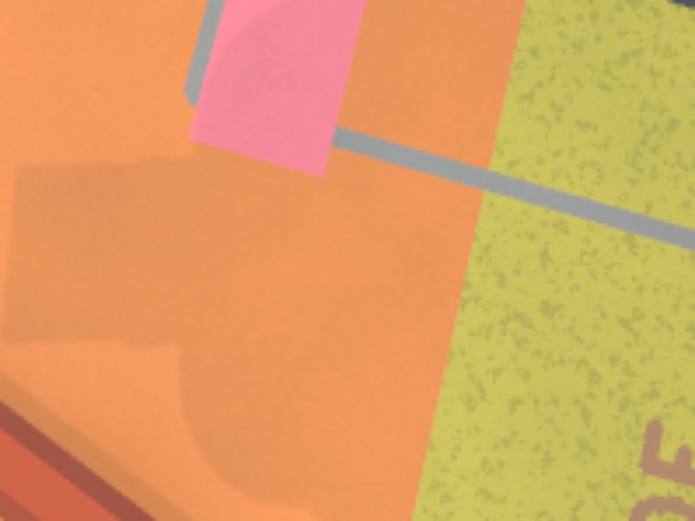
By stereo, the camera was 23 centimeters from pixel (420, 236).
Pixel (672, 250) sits 24 centimeters from the camera.
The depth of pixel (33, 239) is 21 centimeters.
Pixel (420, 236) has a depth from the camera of 23 centimeters.
